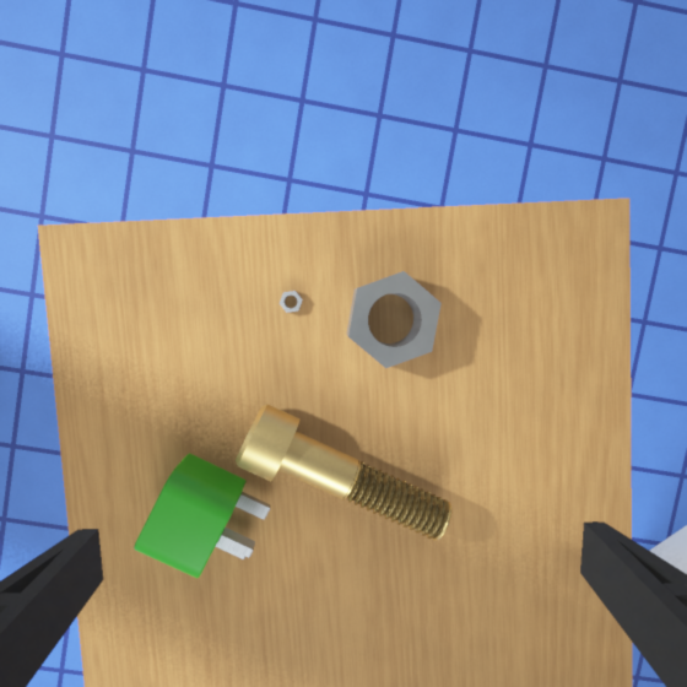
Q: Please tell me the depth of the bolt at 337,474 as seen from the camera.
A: Around 22.3 centimetres.
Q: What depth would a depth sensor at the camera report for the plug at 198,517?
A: Around 21 centimetres.
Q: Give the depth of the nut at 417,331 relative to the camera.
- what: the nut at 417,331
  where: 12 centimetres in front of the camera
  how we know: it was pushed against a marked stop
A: 12 centimetres.
